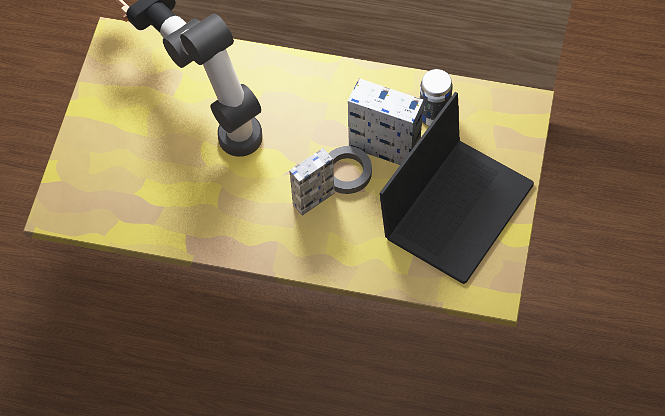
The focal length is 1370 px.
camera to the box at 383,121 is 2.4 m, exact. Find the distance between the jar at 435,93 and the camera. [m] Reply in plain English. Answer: In camera coordinates, the jar at 435,93 has a depth of 2.4 m.
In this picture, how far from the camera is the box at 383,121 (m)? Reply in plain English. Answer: The box at 383,121 is at a depth of 2.4 m.
